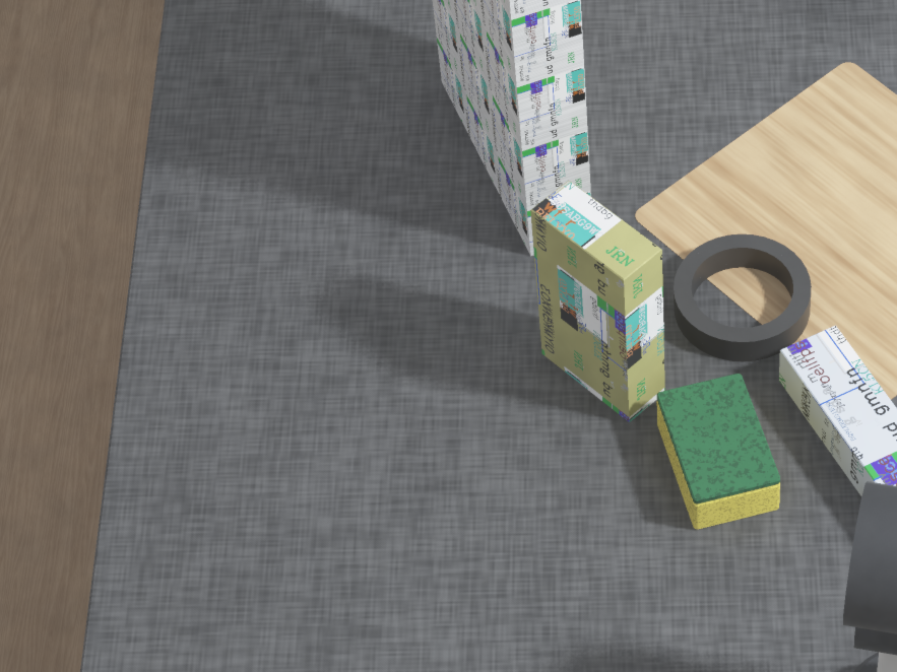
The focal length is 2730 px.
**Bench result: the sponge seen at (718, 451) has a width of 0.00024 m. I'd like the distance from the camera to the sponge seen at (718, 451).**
approx. 1.93 m

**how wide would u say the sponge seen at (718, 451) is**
0.00024 m can't be right. It looks like about 0.07 m.

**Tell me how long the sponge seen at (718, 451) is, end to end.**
approx. 0.1 m

